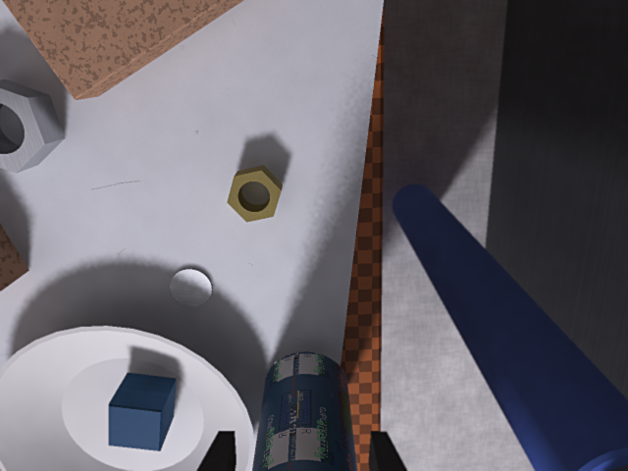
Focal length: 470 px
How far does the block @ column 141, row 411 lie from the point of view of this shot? 26.6 centimeters
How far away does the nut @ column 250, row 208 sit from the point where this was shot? 25.2 centimeters
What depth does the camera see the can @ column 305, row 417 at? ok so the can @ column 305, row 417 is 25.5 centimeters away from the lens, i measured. 25.5 centimeters
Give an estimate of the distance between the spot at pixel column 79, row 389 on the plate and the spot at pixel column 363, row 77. 28 centimeters
